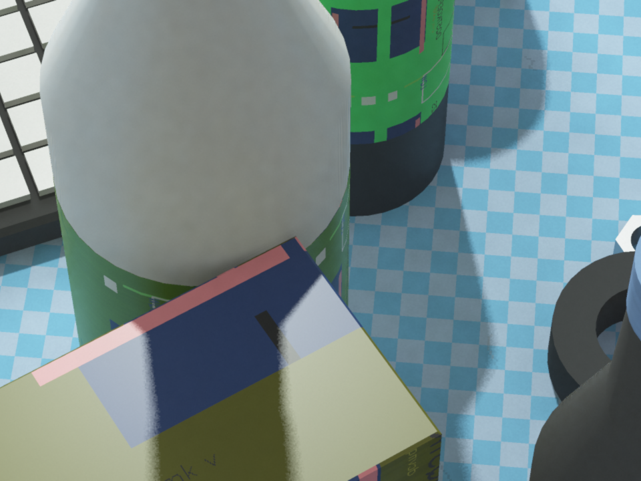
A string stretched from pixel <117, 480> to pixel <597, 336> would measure 24.9cm.
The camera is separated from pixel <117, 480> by 56.4cm.
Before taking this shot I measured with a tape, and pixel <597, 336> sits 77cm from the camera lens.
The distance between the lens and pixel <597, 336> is 77cm.
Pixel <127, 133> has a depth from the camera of 56.8cm.
